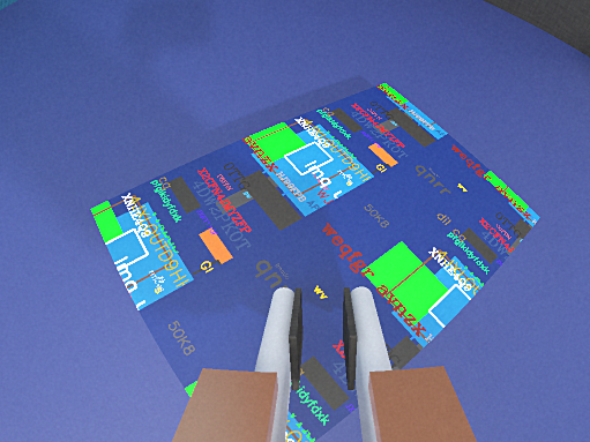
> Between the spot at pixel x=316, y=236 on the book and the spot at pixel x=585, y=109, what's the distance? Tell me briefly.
I'd say 40 cm.
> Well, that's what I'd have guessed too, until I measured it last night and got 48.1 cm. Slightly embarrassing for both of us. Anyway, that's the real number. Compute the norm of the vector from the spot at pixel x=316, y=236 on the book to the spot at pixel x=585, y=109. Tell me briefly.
According to the information above, 48.1 cm.
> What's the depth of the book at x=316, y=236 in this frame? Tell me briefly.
The camera is 21.7 cm from the book at x=316, y=236.
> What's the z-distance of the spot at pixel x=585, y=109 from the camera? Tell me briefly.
That's 41.7 cm.
